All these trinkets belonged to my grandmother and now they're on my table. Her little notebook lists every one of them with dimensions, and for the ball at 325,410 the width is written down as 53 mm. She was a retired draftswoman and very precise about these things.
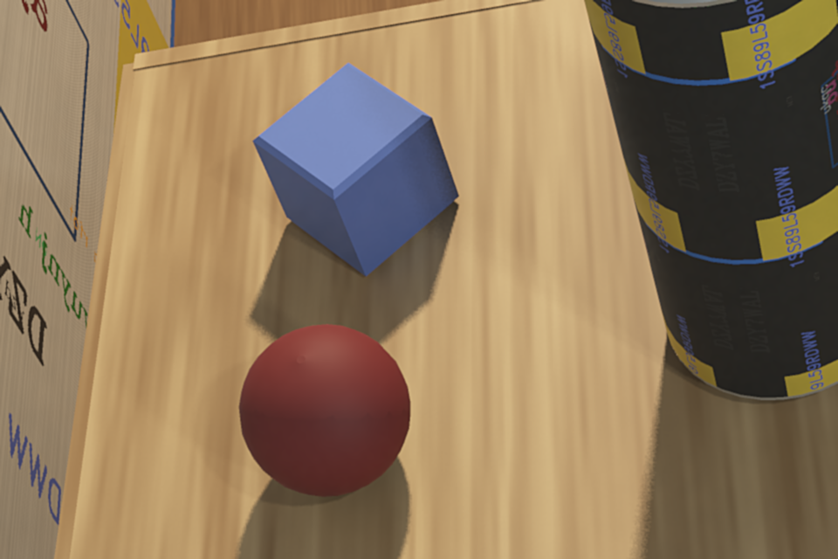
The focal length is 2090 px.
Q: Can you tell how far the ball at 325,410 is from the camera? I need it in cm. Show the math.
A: True span ≈ 5.3 cm, as given
Opposite edges: (264, 471), (385, 350)
Span in pixels = sqrt((385 - 264)^2 + (471 - 350)^2) = 171 px
Distance = focal length * true span / span in pixels = 2090 * 5.3 / 171 = 64.8 cm
